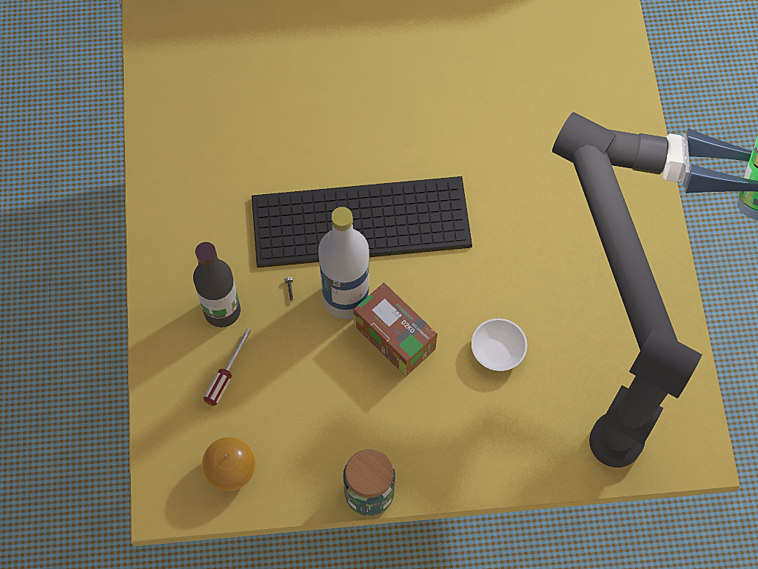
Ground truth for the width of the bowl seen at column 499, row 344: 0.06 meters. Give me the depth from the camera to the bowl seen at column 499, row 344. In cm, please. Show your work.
True span ≈ 6.0 cm (your figure)
Edges: (471, 344), (526, 344)
Apparent span = 526 - 471 = 55 px
Focal length ≈ 1290 px
Depth = focal length · true span / apparent span = 1290 · 6.0 / 55 = 140.7 cm
